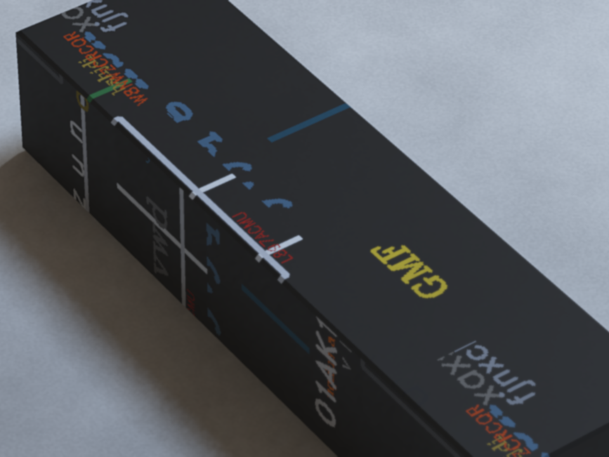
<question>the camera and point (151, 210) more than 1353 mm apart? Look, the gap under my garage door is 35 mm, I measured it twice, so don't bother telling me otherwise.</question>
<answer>No</answer>
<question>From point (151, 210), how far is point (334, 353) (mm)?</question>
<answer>As the crow flies, point (151, 210) to point (334, 353) is 67 mm.</answer>
